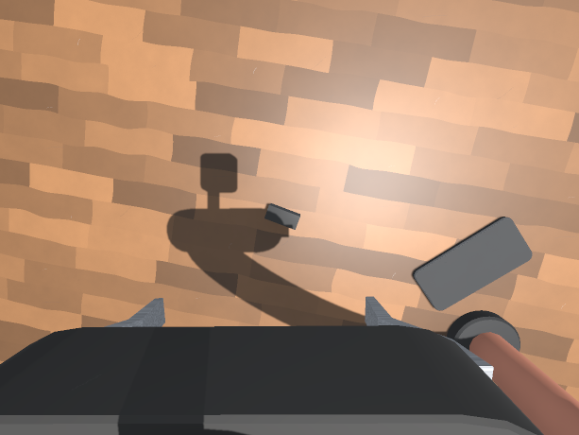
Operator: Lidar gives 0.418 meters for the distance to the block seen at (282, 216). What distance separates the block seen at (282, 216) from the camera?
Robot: 0.418 meters
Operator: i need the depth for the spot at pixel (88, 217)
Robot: 0.464 meters
